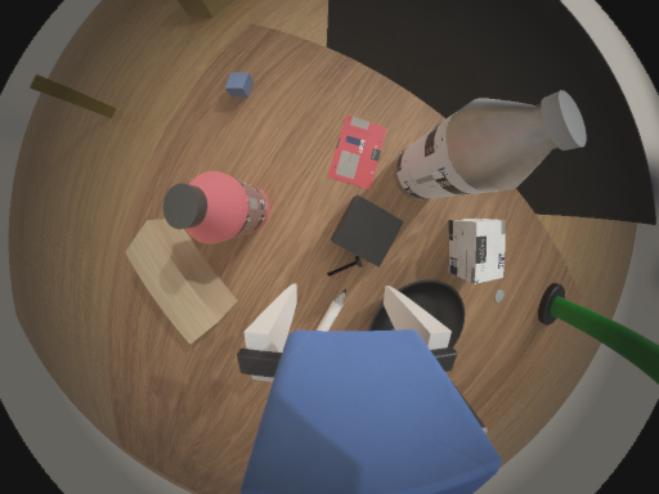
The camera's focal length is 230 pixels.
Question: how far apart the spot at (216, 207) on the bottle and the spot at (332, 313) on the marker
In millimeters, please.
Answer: 185 mm.

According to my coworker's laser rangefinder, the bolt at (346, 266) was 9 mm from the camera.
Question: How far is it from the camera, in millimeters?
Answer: That 9 mm doesn't fit this picture. I'd estimate 266 mm.

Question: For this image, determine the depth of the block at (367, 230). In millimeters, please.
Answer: 233 mm.

